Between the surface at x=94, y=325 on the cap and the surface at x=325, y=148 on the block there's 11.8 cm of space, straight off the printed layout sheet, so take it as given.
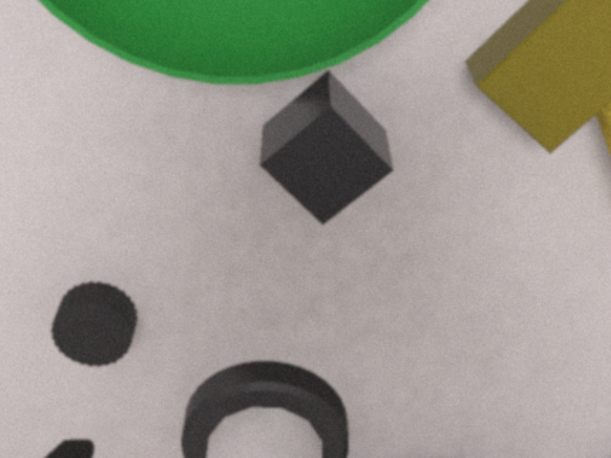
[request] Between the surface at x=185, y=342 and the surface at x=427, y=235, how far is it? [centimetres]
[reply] 10.5 cm
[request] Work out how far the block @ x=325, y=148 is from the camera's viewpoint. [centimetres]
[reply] 28.5 cm
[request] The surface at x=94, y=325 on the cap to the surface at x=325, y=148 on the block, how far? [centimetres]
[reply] 11.8 cm
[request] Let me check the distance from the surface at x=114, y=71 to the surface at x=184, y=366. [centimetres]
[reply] 12.7 cm
